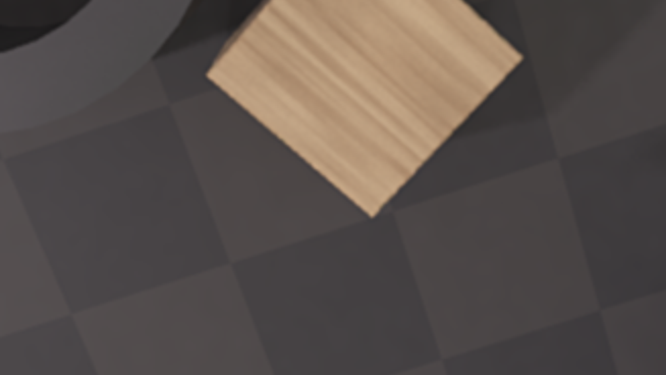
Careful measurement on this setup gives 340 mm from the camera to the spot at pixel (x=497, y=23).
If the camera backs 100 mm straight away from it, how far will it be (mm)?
440 mm
